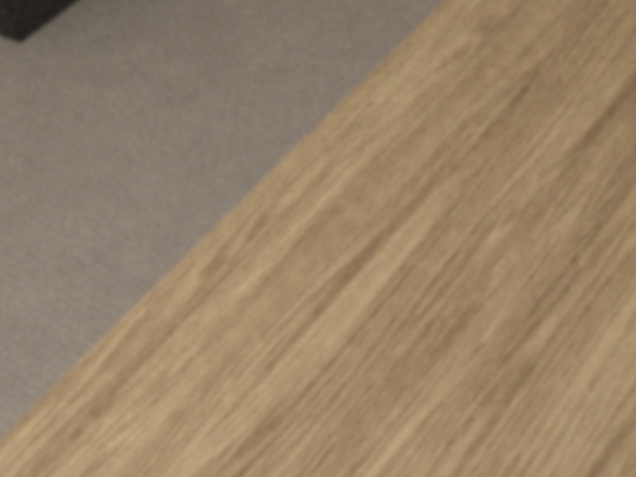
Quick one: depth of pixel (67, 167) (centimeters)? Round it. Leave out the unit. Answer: 190
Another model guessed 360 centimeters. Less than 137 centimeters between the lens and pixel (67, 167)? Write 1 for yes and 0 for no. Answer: 0
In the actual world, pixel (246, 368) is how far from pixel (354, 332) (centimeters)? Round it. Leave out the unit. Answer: 5
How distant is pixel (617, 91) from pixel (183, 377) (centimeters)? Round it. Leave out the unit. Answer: 30
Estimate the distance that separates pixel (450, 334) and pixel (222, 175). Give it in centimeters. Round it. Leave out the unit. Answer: 134
